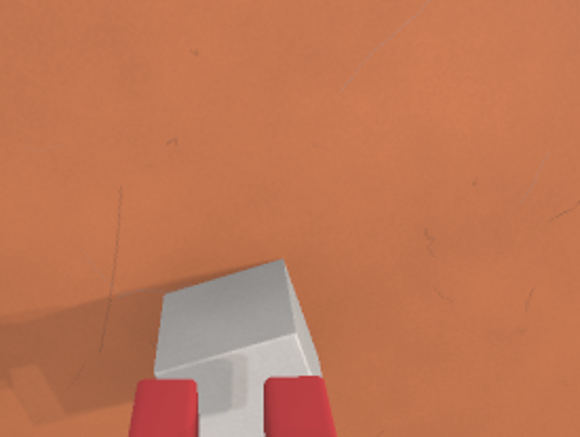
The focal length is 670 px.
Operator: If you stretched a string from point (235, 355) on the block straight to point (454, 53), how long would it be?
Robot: approximately 7cm
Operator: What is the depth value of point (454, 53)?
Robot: approximately 13cm
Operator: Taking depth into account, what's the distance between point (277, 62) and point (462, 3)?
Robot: approximately 3.5cm
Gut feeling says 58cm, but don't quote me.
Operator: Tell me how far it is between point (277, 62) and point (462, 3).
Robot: approximately 3.5cm
